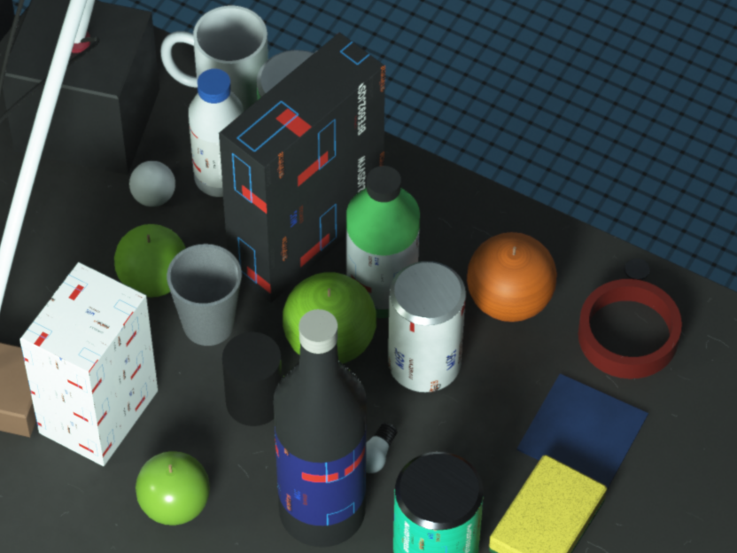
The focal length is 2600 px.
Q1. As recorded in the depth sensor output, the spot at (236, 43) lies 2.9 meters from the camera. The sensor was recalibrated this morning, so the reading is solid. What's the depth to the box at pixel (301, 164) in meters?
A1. 2.65 meters.

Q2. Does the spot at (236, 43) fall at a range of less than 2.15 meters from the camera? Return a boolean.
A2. False

